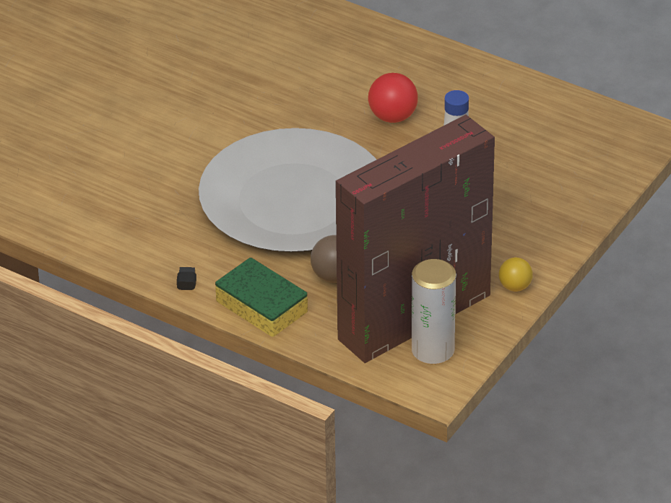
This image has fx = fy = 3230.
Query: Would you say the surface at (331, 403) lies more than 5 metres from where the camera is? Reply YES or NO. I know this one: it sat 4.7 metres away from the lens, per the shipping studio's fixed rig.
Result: NO
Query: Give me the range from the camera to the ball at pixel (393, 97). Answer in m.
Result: It's 3.88 metres away.
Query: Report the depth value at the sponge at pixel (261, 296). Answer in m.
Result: 3.65 metres from the camera.
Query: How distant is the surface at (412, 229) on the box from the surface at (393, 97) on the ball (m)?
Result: It comes to 0.39 metres.
